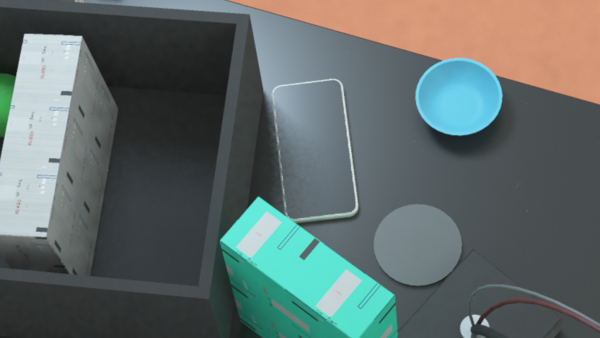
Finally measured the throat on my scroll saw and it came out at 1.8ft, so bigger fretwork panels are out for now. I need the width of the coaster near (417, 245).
I'd put it at 0.3ft.
